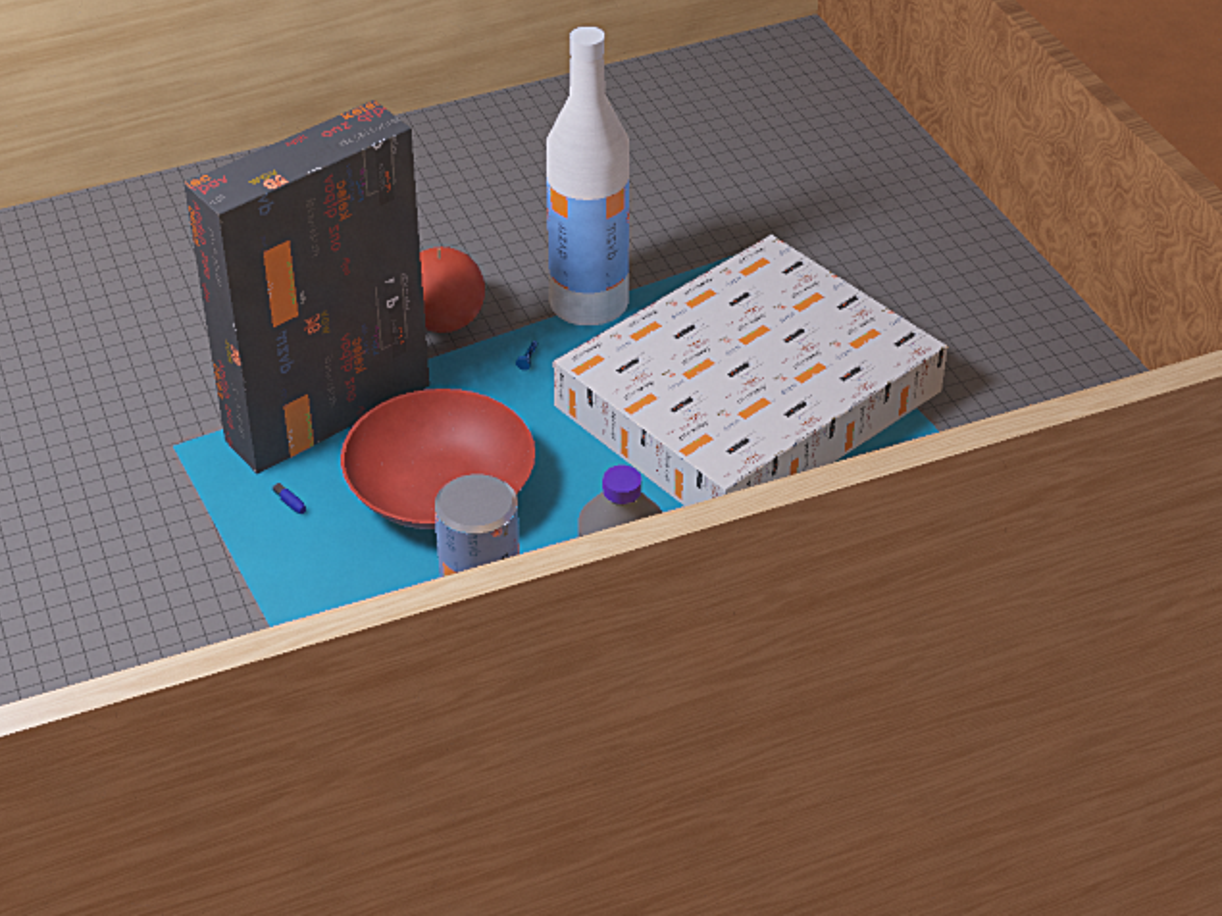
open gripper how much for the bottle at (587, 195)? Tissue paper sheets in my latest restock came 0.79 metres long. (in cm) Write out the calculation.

Depth ≈ 193.7 cm
Endpoints: (547, 176), (628, 176)
Apparent size = 628 - 547 = 81 px
Focal length ≈ 2130 px
Real size = depth * apparent size / focal length = 193.7 * 81 / 2130 = 7.4 cm
